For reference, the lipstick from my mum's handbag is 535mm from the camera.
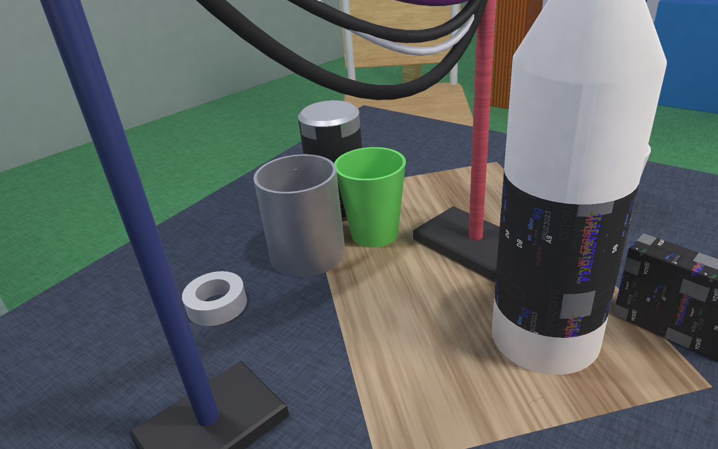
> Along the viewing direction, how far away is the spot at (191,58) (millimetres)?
Roughly 3274mm
